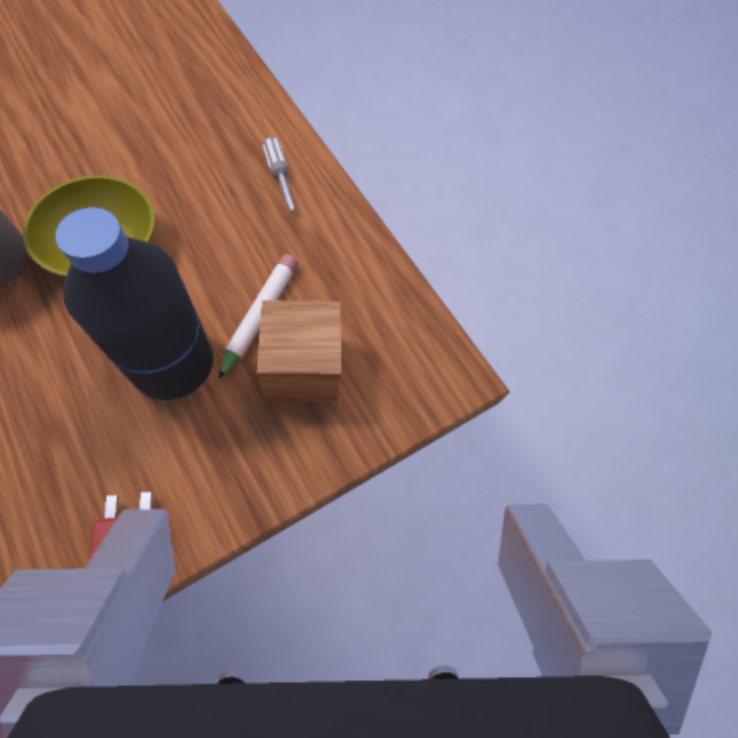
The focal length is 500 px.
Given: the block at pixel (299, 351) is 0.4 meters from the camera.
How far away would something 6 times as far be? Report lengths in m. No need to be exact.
2.4
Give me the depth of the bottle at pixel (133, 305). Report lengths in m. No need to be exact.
0.32
